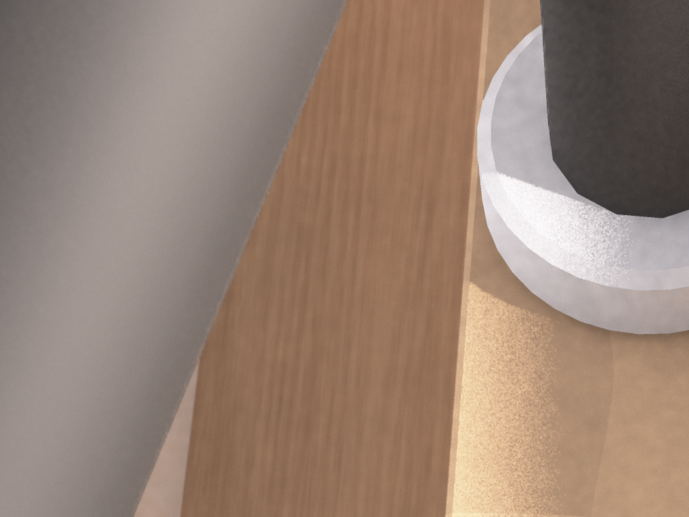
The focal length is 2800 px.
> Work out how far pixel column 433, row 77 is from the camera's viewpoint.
about 1899 mm
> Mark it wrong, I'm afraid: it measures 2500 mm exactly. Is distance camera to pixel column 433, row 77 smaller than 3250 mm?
yes
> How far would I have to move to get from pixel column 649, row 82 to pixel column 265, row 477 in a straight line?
about 1451 mm
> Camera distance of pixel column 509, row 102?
about 1025 mm
